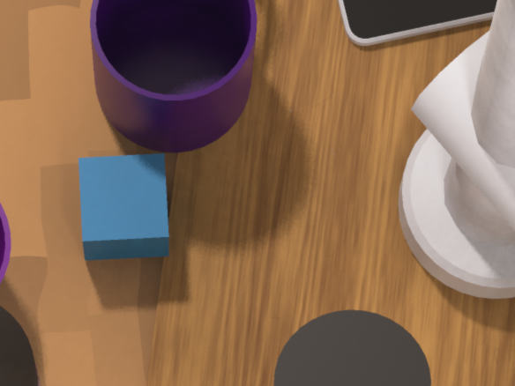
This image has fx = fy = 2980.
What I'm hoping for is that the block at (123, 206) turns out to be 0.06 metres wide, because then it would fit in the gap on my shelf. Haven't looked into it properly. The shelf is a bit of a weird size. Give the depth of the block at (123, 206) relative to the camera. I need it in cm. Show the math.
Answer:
Real size ≈ 4.4 cm
Edge pixels: (81, 209), (166, 204)
Size in pixels = √((166 - 81)² + (209 - 204)²) = 85 px
Distance = focal length · real size / size in pixels = 2980 · 4.4 / 85 = 154.3 cm
